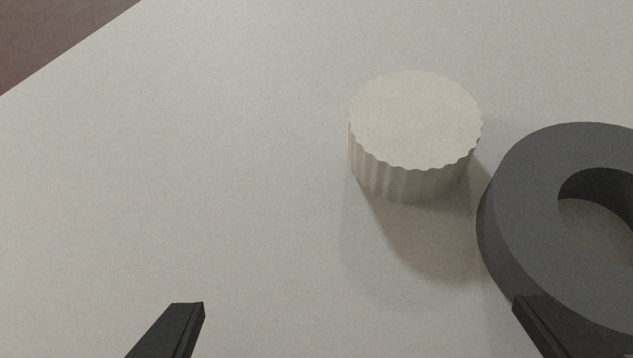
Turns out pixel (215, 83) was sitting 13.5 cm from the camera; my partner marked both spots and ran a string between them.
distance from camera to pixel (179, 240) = 10.5 cm
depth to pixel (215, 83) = 13.5 cm
